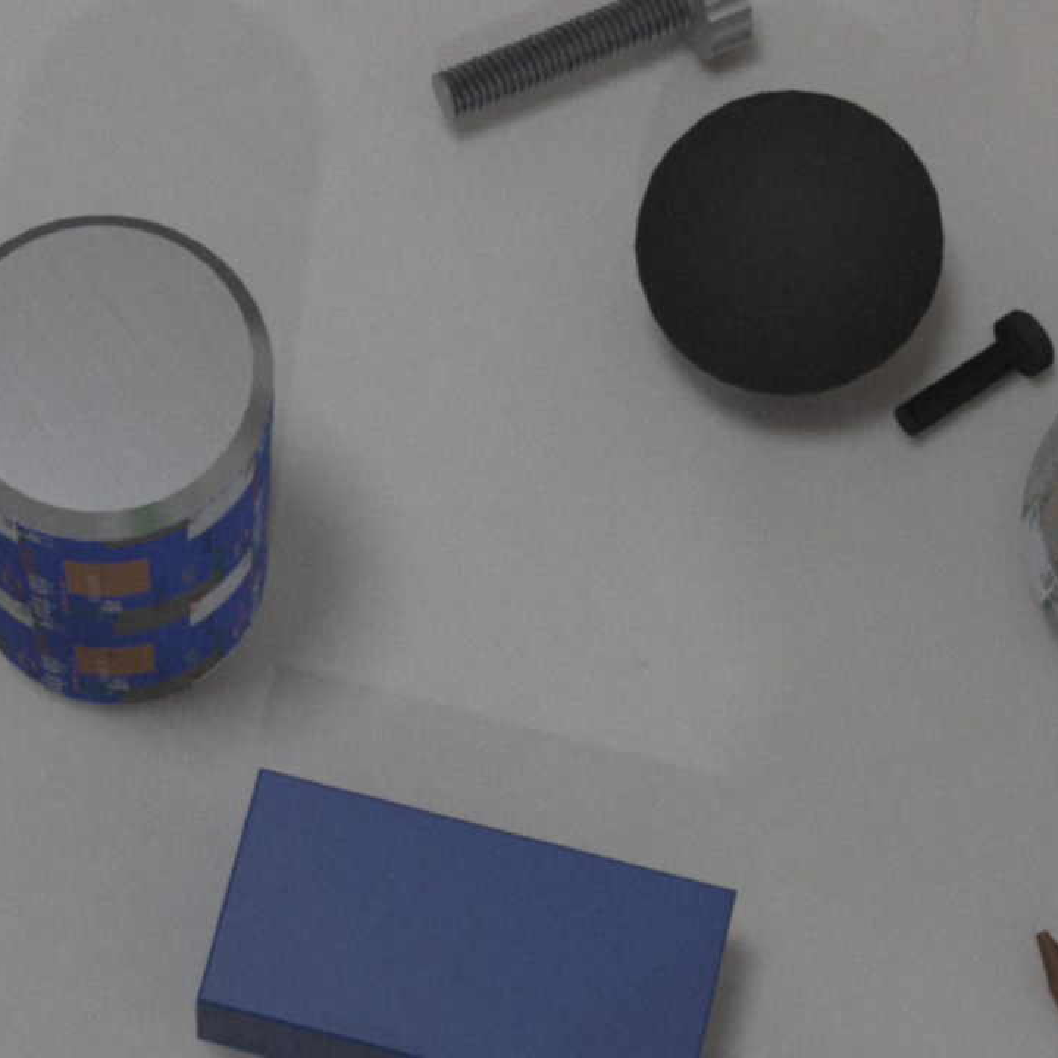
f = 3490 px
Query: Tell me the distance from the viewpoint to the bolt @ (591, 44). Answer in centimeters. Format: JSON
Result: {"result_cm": 79.3}
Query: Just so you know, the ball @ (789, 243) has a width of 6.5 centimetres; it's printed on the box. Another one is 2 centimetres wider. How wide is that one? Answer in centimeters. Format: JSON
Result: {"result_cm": 8.5}
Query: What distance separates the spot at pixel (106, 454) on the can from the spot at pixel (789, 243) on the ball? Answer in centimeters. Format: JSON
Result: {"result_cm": 16.7}
